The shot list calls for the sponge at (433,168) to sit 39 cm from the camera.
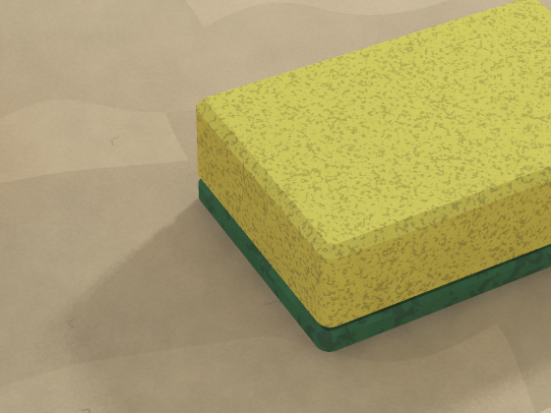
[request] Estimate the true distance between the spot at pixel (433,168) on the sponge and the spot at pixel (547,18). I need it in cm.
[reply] 6.4 cm
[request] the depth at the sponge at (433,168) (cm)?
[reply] 35 cm
